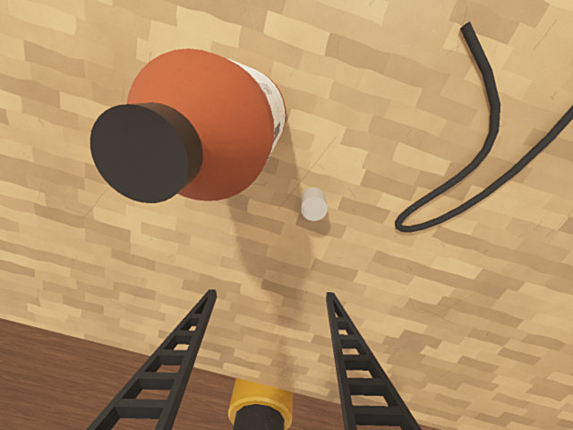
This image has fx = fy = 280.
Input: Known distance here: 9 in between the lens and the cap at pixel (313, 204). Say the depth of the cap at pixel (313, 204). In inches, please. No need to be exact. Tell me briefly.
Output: Seen from the camera, the cap at pixel (313, 204) lies at a depth of 9 in.
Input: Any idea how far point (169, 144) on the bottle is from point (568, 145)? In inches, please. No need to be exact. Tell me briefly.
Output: Straight-line distance, point (169, 144) on the bottle to point (568, 145): 12 in.
